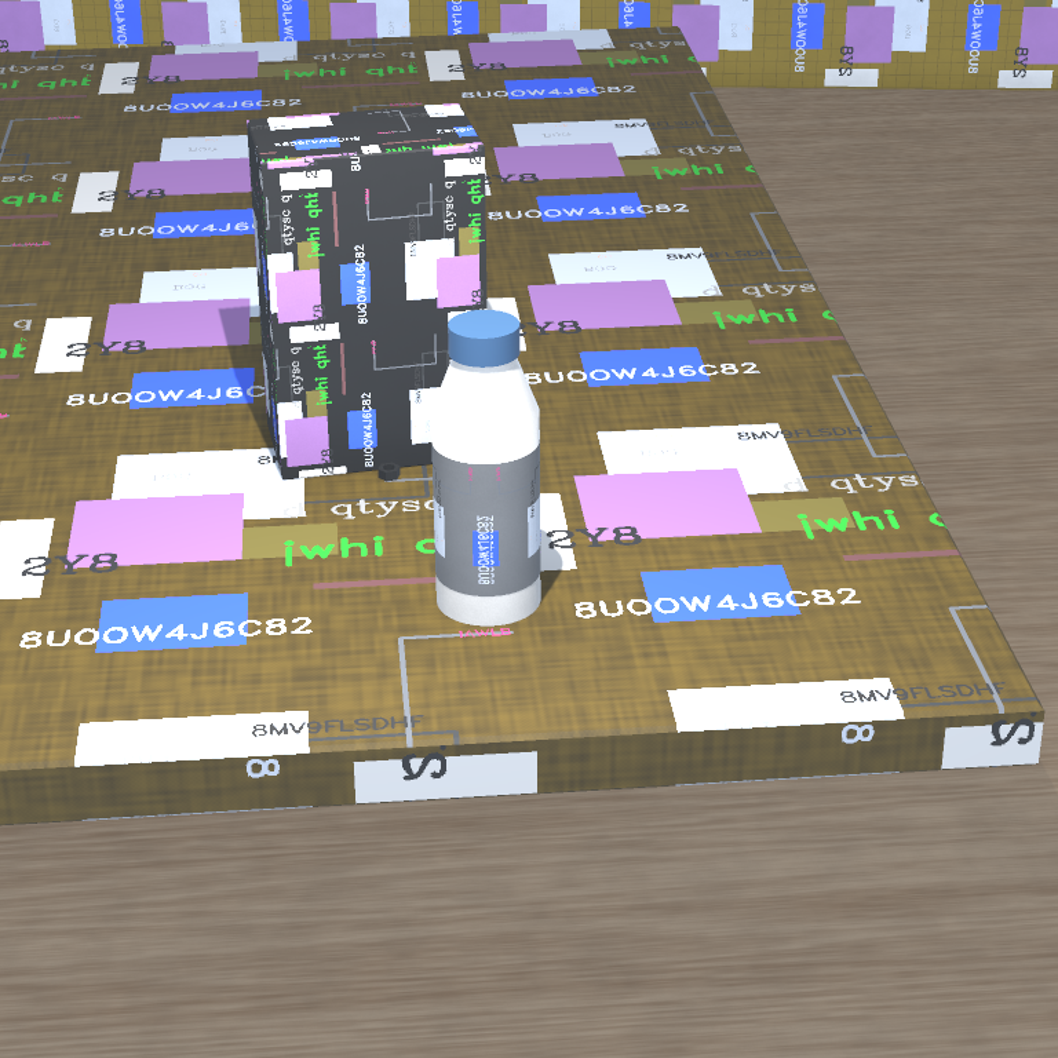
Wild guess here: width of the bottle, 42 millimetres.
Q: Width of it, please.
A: 45 millimetres.
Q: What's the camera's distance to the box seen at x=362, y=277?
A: 1066 millimetres.
